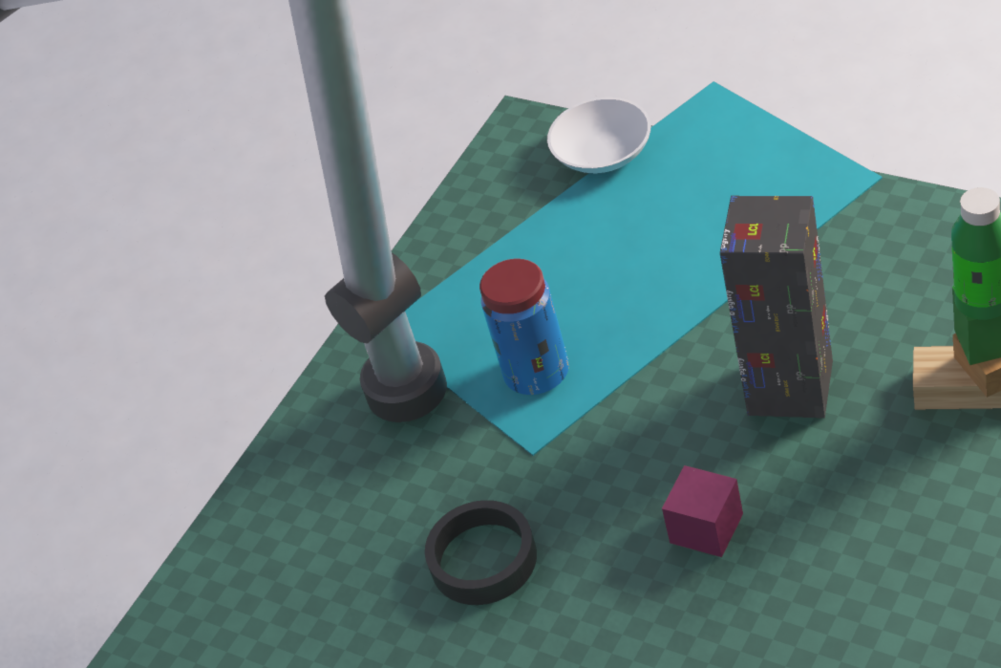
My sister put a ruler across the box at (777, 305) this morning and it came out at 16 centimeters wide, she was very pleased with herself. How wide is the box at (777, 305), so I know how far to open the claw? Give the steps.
Real size = 16.0 cm (as stated)
No estimate is needed, so the answer is 16.0 cm.
